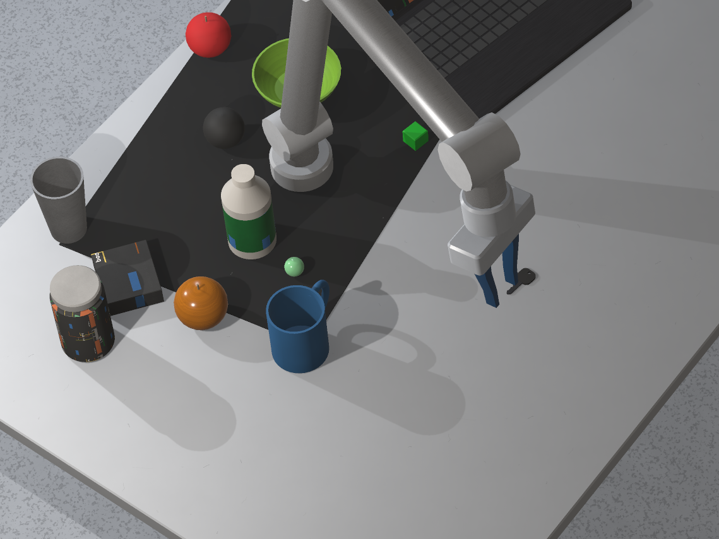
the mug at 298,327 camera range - 11.8 ft.
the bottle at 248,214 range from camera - 11.8 ft.
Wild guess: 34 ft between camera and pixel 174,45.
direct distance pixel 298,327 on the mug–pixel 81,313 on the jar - 0.9 ft.
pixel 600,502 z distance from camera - 13.6 ft.
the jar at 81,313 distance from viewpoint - 11.5 ft.
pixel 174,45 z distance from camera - 15.5 ft.
